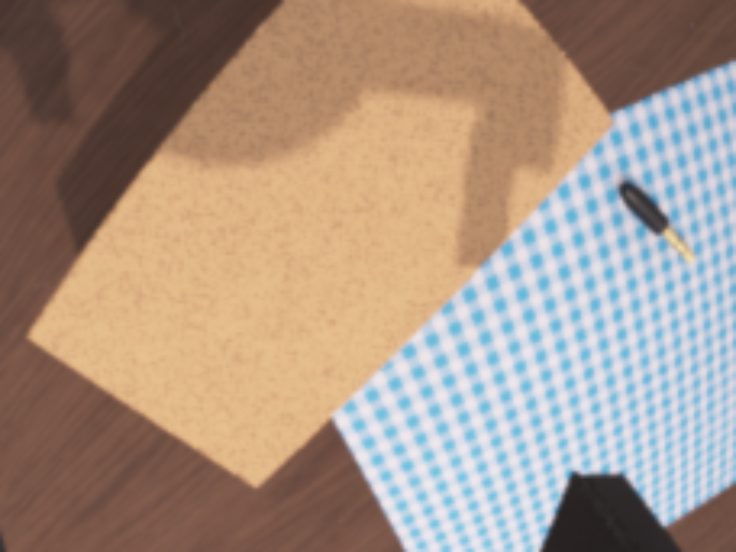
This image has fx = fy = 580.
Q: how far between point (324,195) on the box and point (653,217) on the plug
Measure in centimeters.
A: Just about 17.4 cm.
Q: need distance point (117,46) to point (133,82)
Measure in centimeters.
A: Around 1.5 cm.
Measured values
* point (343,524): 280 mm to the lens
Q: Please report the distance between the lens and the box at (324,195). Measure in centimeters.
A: The camera is 15 cm from the box at (324,195).
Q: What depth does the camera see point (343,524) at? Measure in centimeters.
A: The depth is 28 cm.
